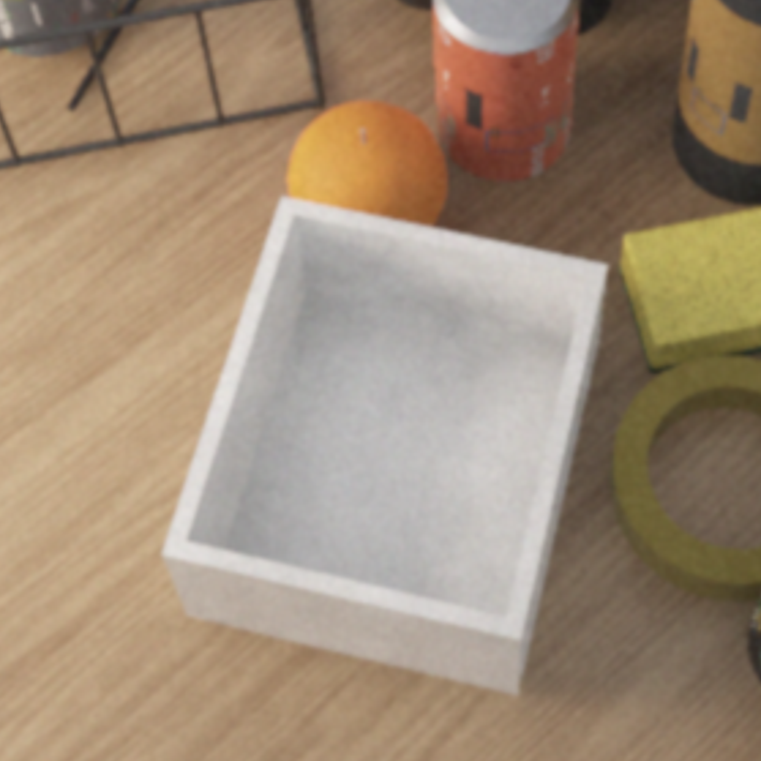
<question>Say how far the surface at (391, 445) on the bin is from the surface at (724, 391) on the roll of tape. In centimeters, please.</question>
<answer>~15.3 cm</answer>
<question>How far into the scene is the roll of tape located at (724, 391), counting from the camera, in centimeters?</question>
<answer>~88.9 cm</answer>
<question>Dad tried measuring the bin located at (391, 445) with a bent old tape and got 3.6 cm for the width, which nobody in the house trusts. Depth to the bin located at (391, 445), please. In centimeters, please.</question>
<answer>~89.3 cm</answer>
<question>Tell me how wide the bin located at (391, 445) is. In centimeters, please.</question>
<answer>~15 cm</answer>
